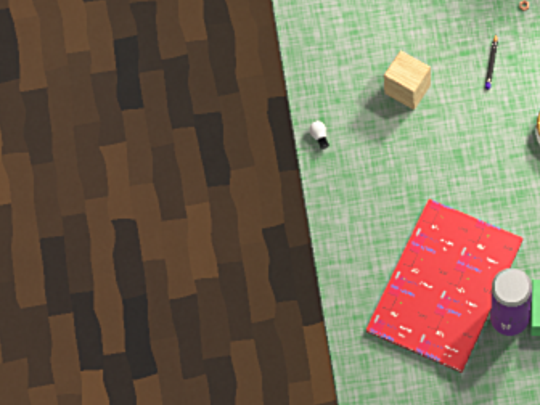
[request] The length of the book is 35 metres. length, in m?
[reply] 35 metres can't be right. It looks like about 0.21 metres.
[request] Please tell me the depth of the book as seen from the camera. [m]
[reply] The depth is 3.29 metres.
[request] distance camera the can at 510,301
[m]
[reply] Close to 3.15 metres.
